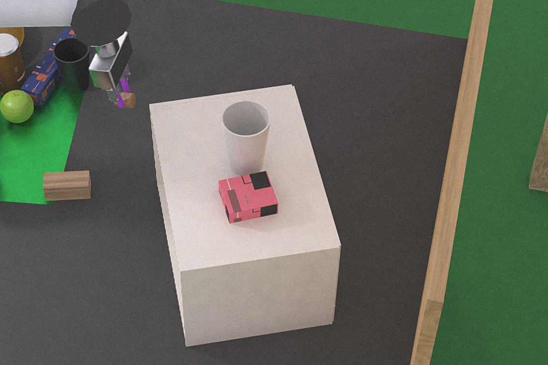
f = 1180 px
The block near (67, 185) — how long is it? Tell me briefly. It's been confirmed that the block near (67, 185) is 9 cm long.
Along its longest axis, the block near (67, 185) measures 9 cm.
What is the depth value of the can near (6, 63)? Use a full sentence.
Along the camera's viewing axis, the can near (6, 63) is 236 cm out.
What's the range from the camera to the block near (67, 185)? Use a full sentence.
The block near (67, 185) has a depth from the camera of 224 cm.
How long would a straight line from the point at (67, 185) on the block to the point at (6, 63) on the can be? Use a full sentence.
A straight line from the point at (67, 185) on the block to the point at (6, 63) on the can would be 31 cm long.
